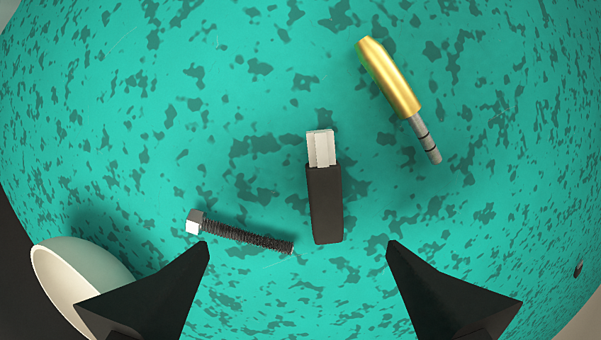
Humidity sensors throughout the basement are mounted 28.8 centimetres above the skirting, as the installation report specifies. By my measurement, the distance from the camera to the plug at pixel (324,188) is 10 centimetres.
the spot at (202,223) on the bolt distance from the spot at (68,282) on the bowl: 16.4 centimetres
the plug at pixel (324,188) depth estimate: 10 centimetres
